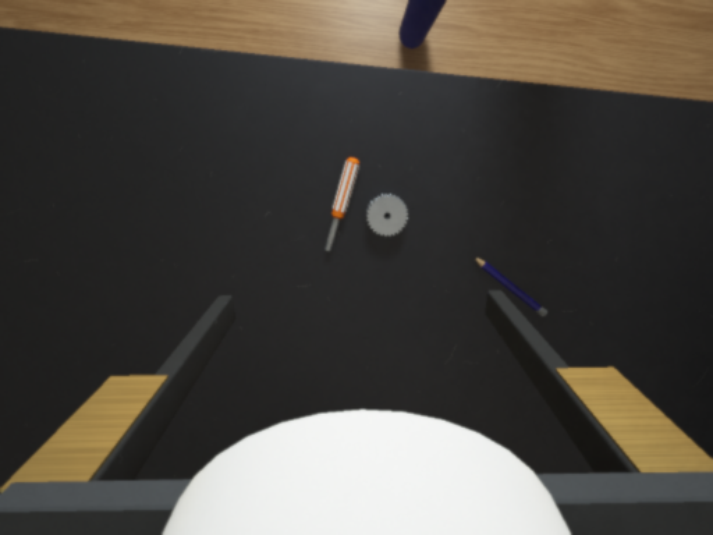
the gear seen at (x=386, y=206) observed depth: 17.4 inches
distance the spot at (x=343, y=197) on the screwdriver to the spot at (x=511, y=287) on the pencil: 9.5 inches
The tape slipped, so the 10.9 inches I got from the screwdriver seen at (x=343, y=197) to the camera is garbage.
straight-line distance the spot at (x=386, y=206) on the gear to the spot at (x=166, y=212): 10.6 inches
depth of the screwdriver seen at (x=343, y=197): 17.4 inches
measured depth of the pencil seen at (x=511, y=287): 18.9 inches
